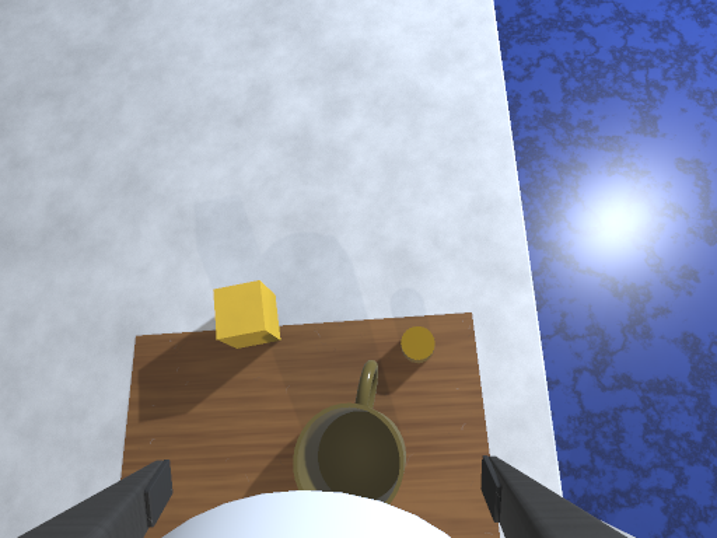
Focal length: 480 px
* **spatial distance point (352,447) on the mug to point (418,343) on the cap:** 10.5 centimetres
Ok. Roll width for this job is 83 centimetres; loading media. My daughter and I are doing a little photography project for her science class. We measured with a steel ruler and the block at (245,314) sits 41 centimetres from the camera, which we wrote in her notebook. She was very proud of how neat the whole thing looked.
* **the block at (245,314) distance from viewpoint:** 41 centimetres
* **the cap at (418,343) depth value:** 41.4 centimetres
